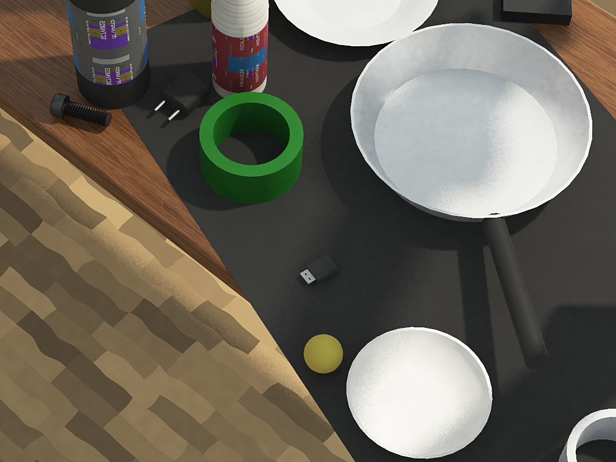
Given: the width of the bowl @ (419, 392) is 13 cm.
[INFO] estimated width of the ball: 3 cm.
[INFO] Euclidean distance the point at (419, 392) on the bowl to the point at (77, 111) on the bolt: 45 cm.
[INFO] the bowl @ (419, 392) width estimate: 13 cm.
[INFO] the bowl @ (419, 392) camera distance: 137 cm.
